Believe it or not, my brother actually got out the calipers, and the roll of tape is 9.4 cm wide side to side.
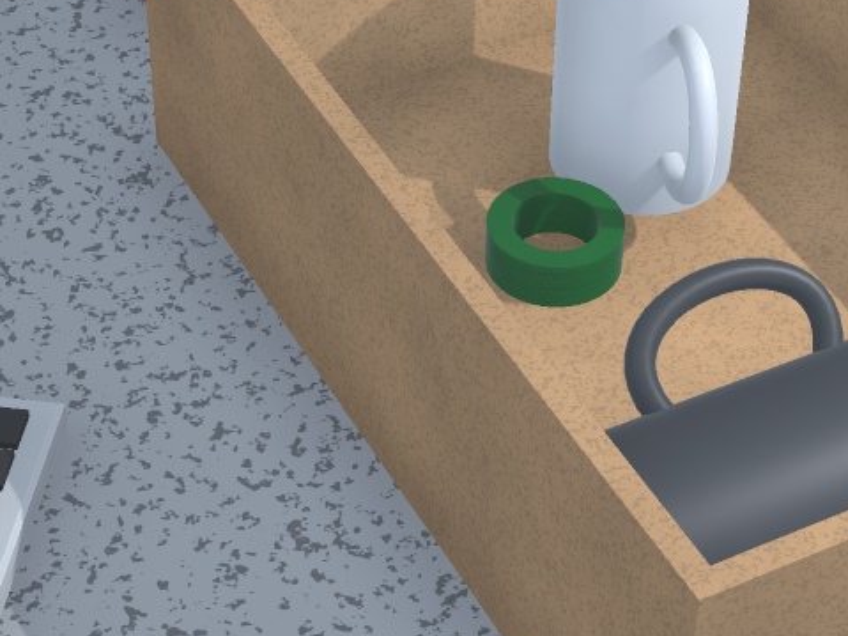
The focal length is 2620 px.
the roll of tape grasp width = 9.4 cm
